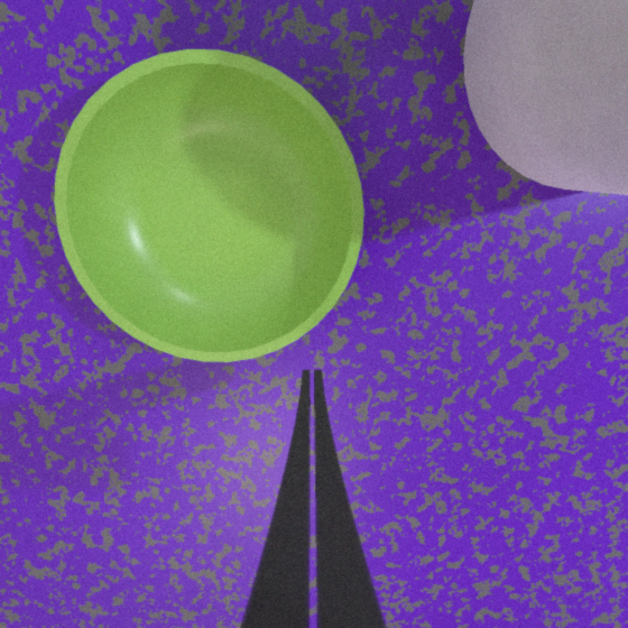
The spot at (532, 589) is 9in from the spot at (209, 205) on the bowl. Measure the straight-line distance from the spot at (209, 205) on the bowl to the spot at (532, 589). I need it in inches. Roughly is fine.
The Euclidean distance from the spot at (209, 205) on the bowl to the spot at (532, 589) measures 9in.
